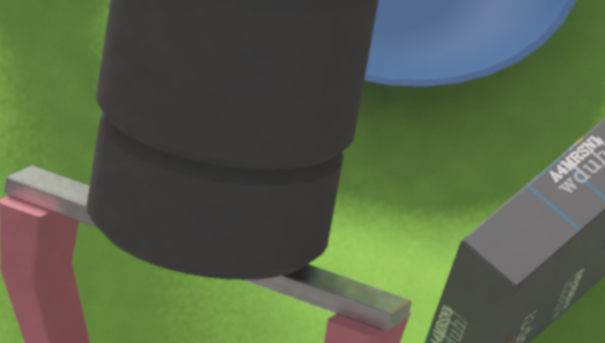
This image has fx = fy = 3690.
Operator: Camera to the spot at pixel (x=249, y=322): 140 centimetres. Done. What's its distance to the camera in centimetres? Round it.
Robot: 140 centimetres.
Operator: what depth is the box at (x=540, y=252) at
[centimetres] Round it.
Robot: 135 centimetres.
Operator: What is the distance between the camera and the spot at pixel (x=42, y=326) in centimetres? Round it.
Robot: 112 centimetres.
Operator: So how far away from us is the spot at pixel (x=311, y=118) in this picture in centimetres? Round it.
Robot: 105 centimetres.
